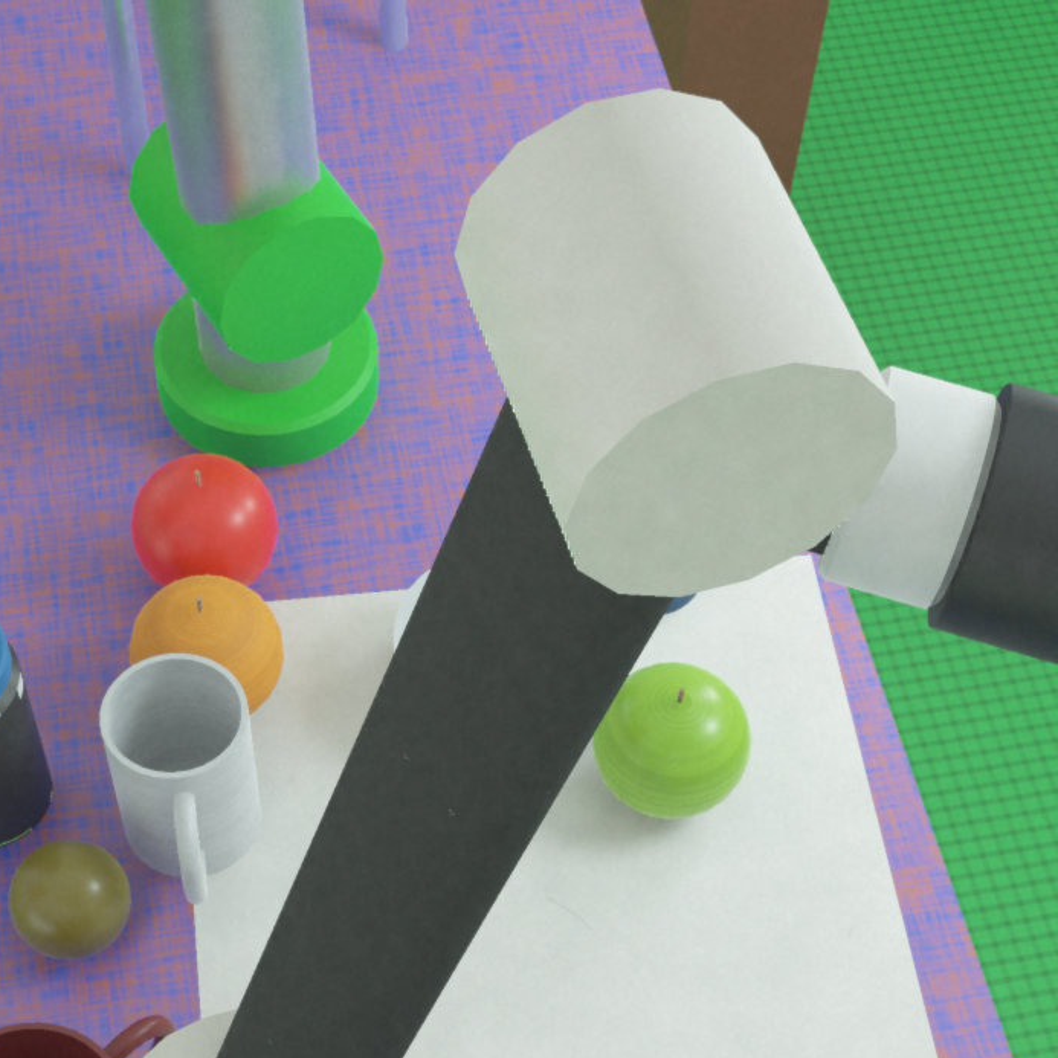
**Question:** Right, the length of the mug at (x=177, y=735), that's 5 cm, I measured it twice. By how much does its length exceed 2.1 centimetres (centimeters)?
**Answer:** It works out to 2.9 centimetres.

